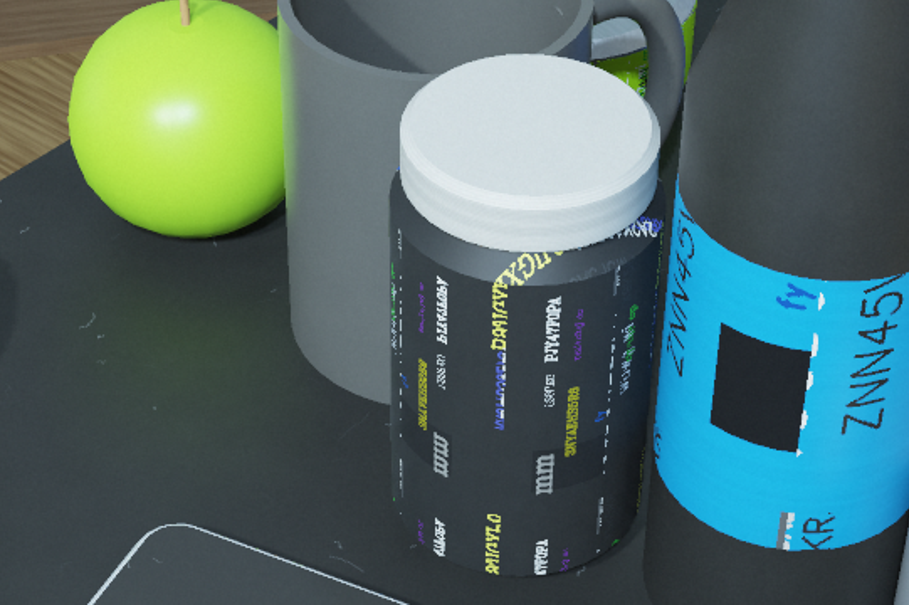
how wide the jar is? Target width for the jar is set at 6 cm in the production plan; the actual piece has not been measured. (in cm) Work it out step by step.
Depth ~ 49.7 cm
Edge pixels: (390, 315), (656, 315)
Apparent span = 656 - 390 = 266 px
Focal length ~ 2260 px
Actual span = depth * apparent span / focal length = 49.7 * 266 / 2260 = 5.8 cm
